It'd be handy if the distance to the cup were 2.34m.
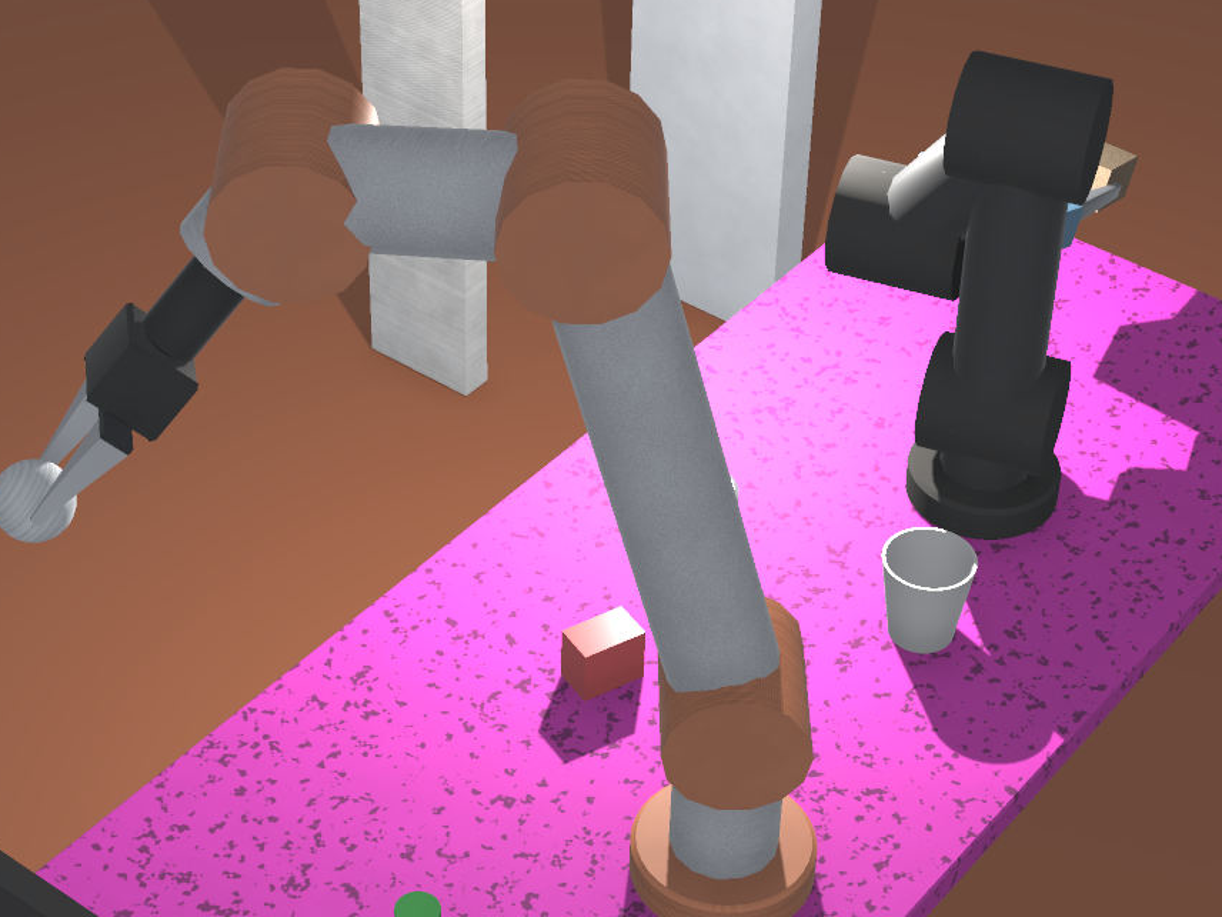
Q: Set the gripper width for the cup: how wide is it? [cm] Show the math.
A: Depth ≈ 228.6 cm
Edges: (885, 589), (968, 589)
Apparent span = 968 − 885 = 83 px
Focal length ≈ 2810 px
Actual span = depth × apparent span / focal length = 228.6 × 83 / 2810 = 6.8 cm
